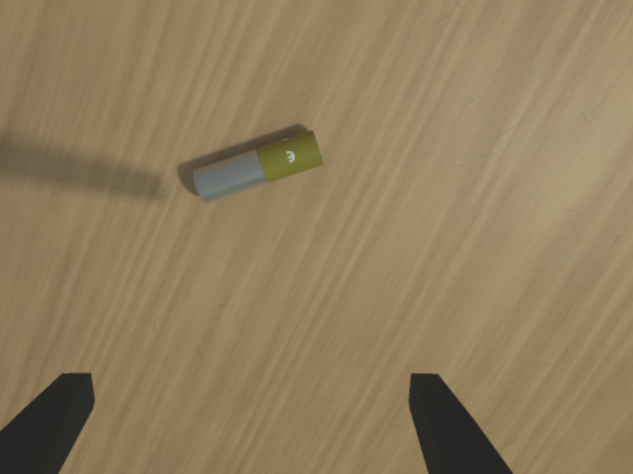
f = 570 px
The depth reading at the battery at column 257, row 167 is 8.7 in.
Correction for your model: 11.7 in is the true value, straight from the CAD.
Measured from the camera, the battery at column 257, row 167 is 11.7 in away.
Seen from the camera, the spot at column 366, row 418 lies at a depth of 14.8 in.
